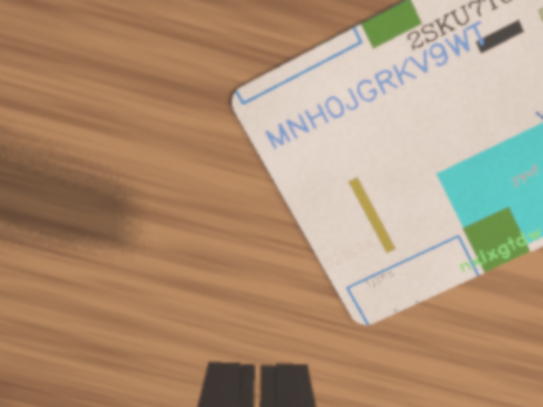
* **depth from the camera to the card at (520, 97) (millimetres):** 155
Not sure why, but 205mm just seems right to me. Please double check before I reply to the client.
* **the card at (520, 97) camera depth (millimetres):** 155
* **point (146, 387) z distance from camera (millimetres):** 179
